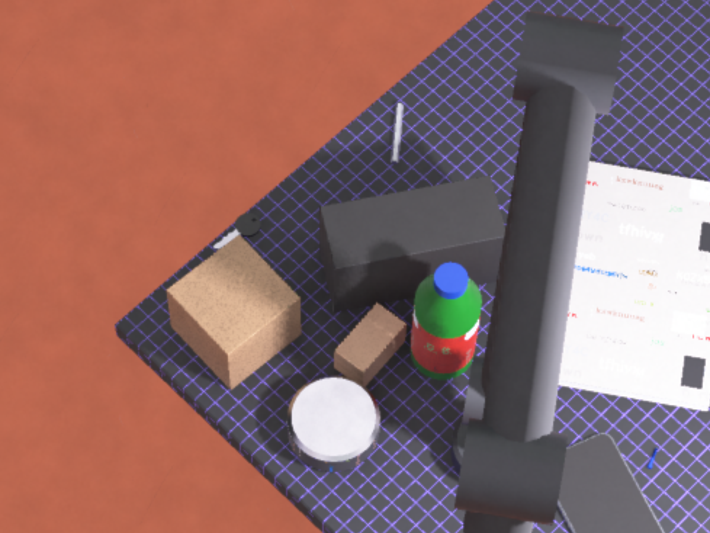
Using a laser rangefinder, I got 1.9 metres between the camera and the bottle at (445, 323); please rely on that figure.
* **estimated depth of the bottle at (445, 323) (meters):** 1.9
